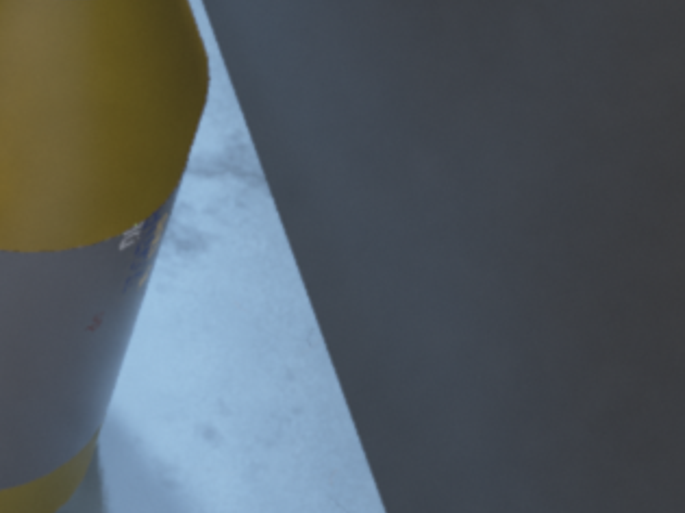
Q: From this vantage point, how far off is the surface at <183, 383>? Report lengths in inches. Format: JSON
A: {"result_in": 12.8}
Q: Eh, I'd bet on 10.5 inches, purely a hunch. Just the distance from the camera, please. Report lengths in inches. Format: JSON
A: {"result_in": 12.8}
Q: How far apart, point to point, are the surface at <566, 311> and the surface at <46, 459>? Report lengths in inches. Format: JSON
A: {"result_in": 3}
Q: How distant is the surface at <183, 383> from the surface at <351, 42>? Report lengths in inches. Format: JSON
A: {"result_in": 2.4}
